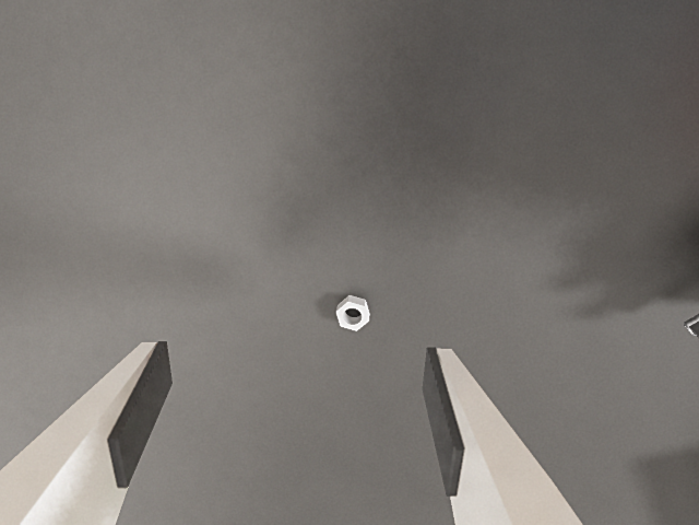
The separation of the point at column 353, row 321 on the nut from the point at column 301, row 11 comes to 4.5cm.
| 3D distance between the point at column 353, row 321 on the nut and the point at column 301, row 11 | 4.5cm. |
